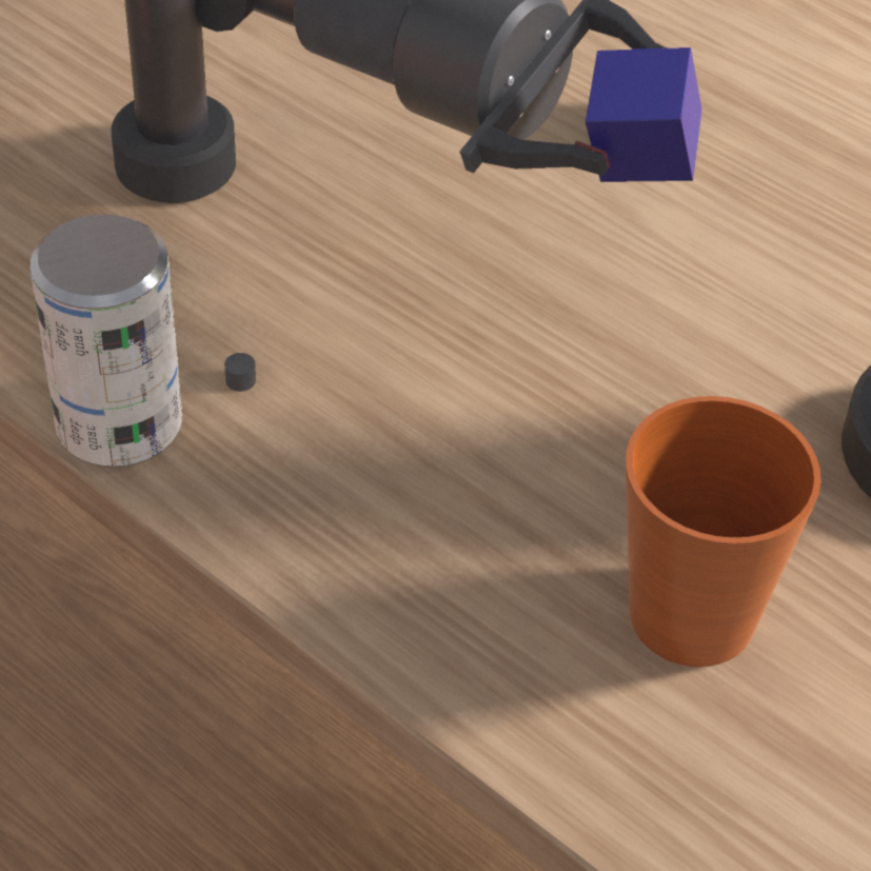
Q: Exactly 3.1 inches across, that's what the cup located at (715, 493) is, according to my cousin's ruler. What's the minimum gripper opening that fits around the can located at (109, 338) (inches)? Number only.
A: 2.5
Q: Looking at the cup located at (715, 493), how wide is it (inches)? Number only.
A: 3.1
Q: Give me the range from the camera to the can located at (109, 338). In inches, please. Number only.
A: 36.8
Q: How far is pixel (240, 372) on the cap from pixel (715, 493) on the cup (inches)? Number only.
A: 10.5
